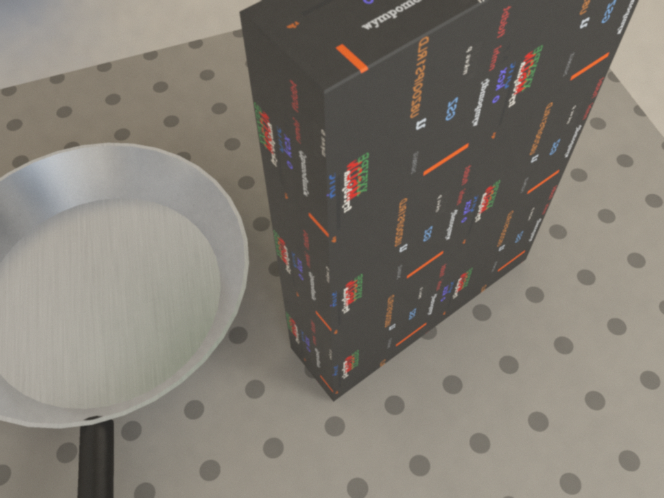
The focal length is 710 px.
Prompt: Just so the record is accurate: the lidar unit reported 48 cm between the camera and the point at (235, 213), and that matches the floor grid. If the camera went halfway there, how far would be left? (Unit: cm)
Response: That would be 24 cm.

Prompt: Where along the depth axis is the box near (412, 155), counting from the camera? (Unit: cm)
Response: The box near (412, 155) sits 28 cm from the camera.

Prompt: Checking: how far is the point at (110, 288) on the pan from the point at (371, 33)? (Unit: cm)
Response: The 3D distance between the point at (110, 288) on the pan and the point at (371, 33) comes to 32.7 cm.

